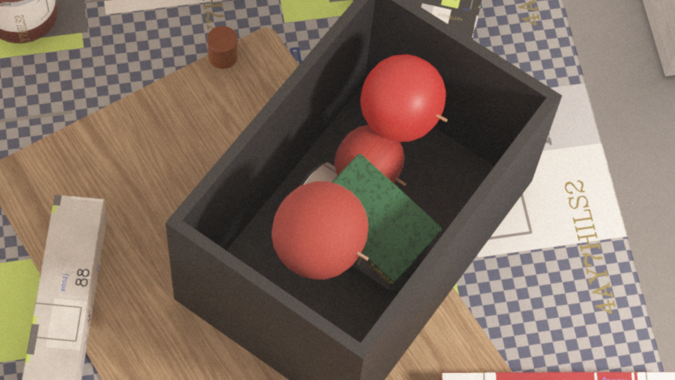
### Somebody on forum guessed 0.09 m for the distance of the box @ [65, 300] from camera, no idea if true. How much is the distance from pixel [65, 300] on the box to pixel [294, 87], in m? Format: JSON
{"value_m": 0.28}

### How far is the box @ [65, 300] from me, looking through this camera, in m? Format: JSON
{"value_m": 1.45}

